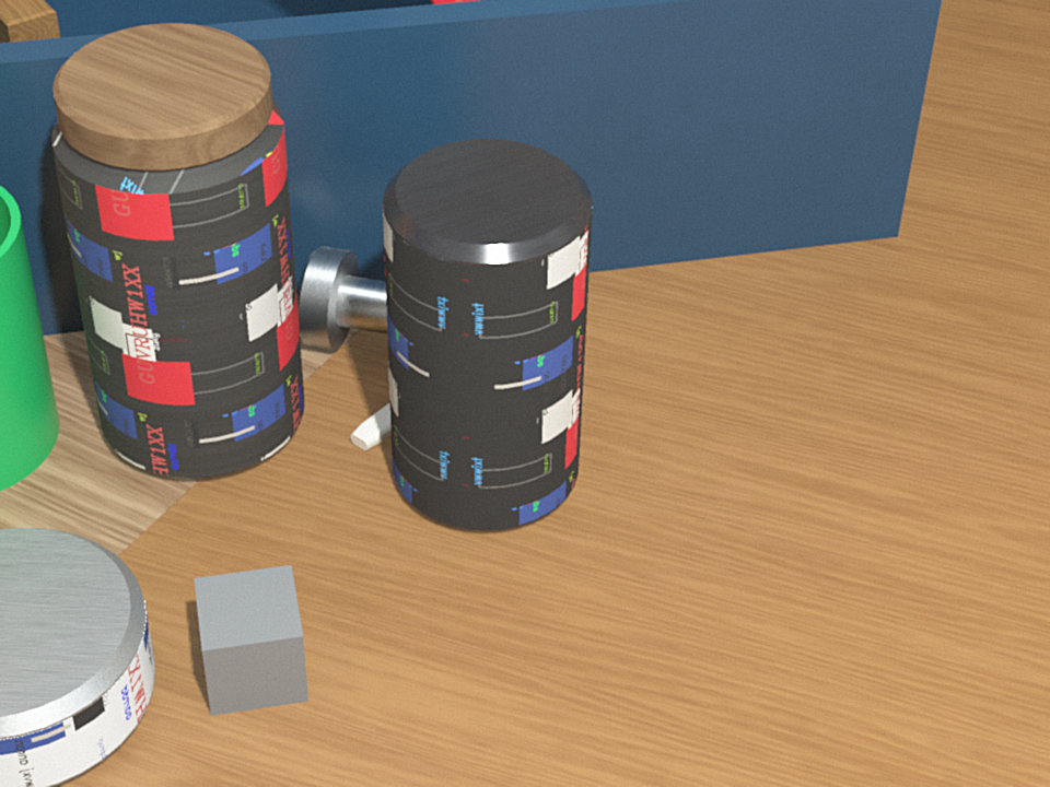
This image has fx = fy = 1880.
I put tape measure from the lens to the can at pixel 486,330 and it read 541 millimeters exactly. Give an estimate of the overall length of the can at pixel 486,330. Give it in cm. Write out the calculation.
Distance from the camera = 54.1 cm (your figure)
Opposite edges: (487, 139), (487, 530)
Size in the image = 530 - 139 = 391 px
Physical size = distance from the camera · size in the image / focal length = 54.1 · 391 / 1880 = 11.3 cm
